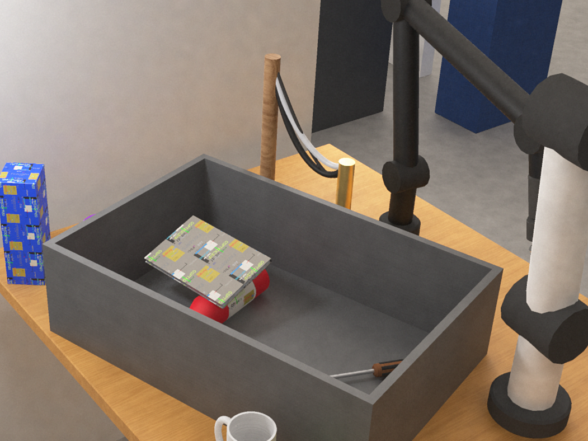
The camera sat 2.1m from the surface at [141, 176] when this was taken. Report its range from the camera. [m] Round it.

2.1

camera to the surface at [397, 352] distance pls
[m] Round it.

1.7

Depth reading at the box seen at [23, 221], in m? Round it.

1.7

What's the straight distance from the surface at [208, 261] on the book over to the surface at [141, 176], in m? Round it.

0.5

